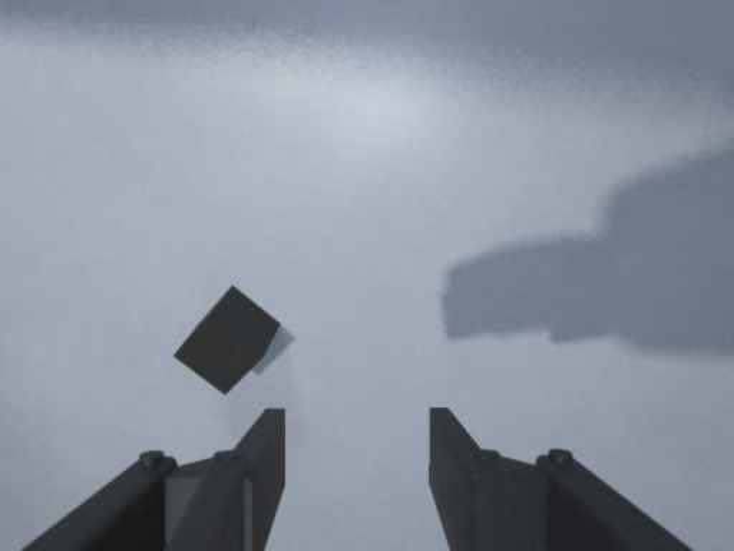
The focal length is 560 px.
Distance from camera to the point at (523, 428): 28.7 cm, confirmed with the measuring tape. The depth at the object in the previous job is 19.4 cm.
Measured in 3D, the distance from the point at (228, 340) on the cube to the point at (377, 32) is 14.4 cm.
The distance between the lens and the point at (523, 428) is 28.7 cm.
